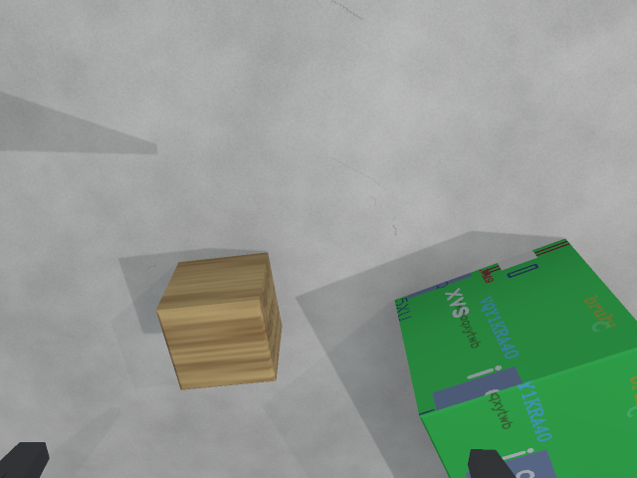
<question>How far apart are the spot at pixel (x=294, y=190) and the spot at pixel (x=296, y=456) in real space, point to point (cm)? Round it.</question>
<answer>Close to 17 cm.</answer>
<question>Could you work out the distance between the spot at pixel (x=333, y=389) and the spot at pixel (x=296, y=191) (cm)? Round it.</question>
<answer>About 12 cm.</answer>
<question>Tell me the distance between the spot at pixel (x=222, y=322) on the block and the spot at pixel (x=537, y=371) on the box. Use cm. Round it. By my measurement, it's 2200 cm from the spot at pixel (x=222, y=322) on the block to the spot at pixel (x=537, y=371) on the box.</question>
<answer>That 2200 cm doesn't fit this picture. I'd estimate 12 cm.</answer>
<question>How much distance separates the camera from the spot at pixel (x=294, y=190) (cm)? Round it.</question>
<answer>It's roughly 25 cm from the lens.</answer>
